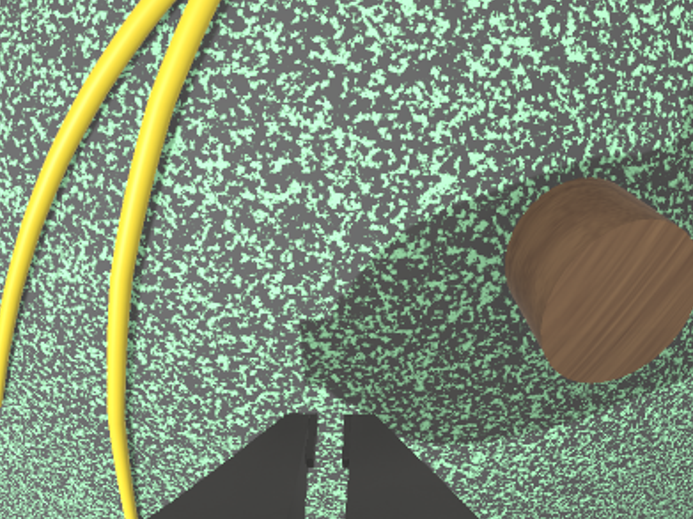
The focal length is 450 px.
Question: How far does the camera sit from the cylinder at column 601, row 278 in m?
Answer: 0.08 m

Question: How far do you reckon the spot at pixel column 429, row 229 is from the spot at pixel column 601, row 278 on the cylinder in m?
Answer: 0.042 m

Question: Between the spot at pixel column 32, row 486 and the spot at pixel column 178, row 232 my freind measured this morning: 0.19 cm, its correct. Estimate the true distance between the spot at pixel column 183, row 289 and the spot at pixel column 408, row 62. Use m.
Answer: 0.079 m

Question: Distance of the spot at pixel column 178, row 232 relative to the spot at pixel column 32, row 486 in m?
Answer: 0.19 cm can't be right. It looks like about 0.188 m.

